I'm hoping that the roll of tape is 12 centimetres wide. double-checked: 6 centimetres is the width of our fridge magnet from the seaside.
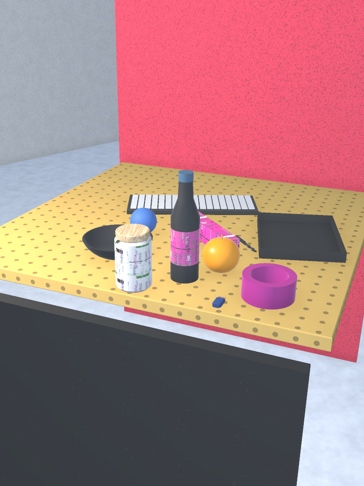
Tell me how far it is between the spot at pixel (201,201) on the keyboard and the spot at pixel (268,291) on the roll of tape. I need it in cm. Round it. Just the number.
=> 58
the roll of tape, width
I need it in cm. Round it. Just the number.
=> 10
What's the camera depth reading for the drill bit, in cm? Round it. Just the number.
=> 140
